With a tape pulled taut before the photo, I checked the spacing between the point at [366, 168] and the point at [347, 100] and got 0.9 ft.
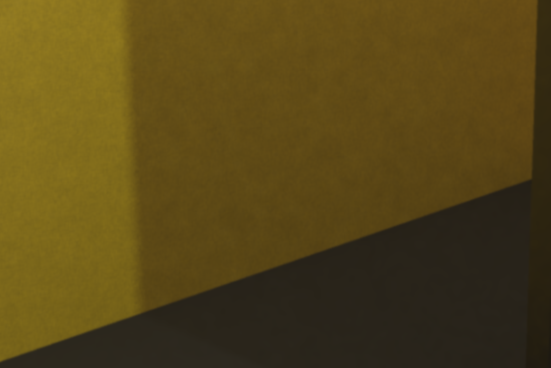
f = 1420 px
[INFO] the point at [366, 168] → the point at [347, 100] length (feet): 0.9
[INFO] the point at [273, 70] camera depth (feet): 14.9
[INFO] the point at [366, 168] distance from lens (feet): 16.3
